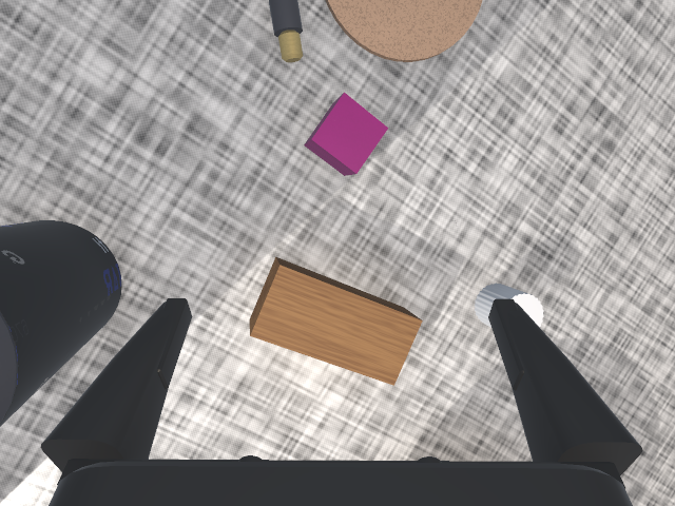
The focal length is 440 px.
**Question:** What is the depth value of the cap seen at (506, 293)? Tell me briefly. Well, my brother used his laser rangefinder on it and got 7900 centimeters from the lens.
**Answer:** Roughly 26.4 centimeters. The 7900 centimeters figure must have the wrong number or unit.

